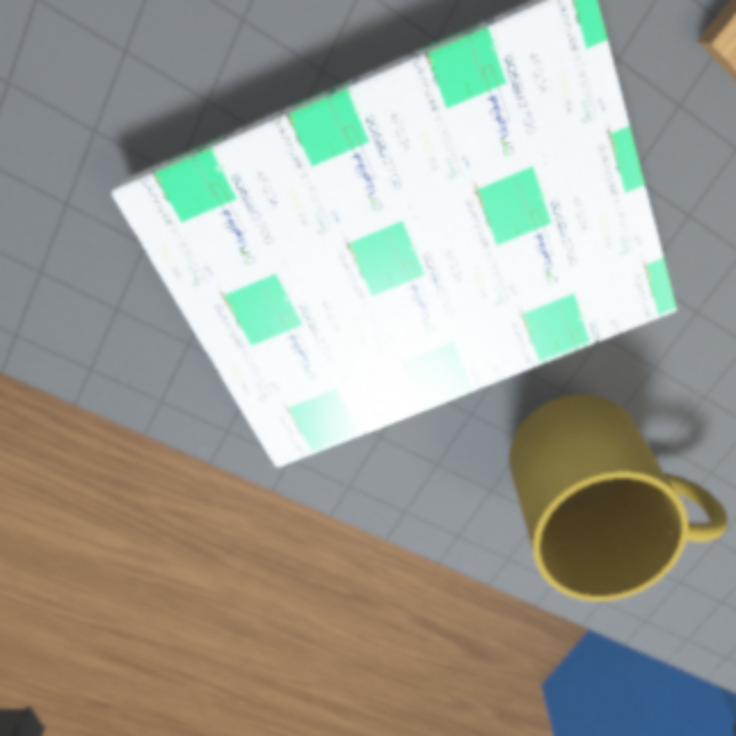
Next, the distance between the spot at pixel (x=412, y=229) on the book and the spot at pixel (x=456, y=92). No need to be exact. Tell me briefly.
Approximately 6 centimeters.
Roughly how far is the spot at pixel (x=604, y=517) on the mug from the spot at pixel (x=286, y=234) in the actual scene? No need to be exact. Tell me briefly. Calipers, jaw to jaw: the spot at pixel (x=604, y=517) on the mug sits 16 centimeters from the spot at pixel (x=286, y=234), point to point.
You said it's 16 centimeters.
